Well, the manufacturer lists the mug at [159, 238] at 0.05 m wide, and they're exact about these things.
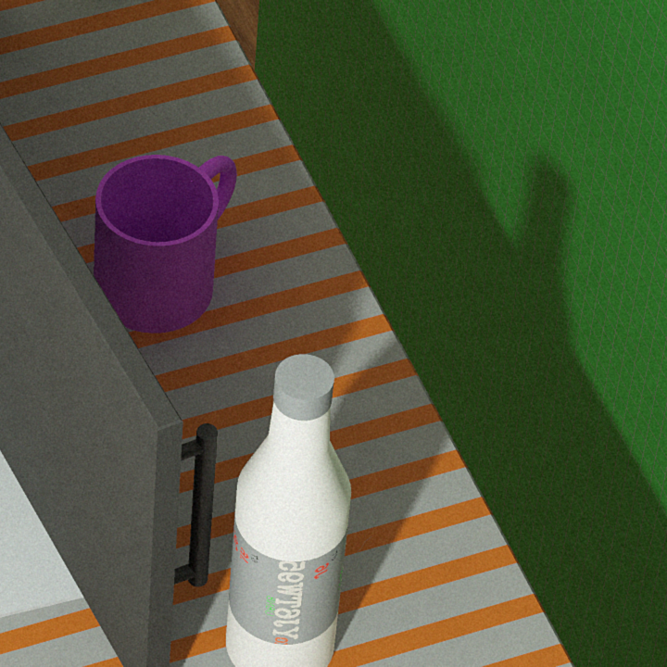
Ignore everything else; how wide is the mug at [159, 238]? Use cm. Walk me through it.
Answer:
Real size ≈ 5.0 cm (as stated)
No estimate is needed, so the answer is 5.0 cm.
